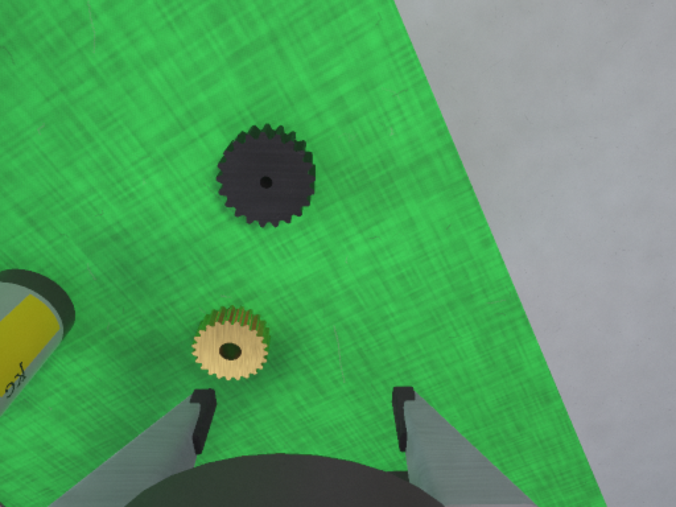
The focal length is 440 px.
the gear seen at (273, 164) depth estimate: 21.3cm.
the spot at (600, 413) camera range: 143.3cm.
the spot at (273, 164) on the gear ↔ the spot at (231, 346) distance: 13cm.
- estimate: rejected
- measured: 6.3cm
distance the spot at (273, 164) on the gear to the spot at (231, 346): 6.3cm.
